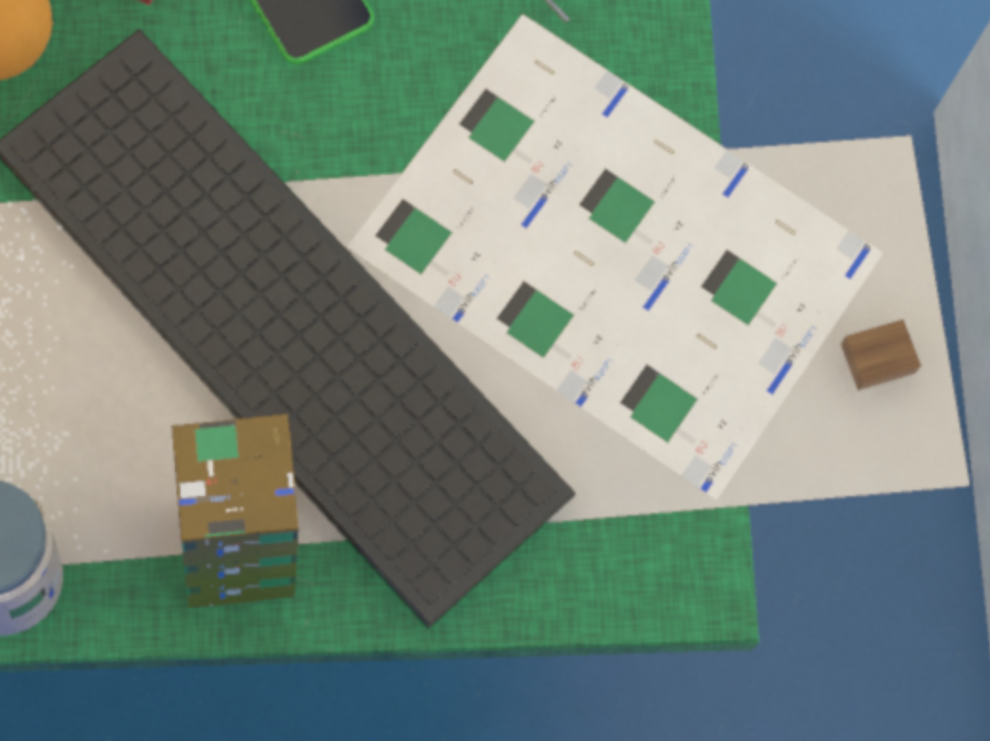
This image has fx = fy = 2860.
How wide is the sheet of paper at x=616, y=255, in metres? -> 0.21 metres
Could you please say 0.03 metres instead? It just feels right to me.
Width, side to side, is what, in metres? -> 0.21 metres
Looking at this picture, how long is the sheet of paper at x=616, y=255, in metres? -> 0.3 metres
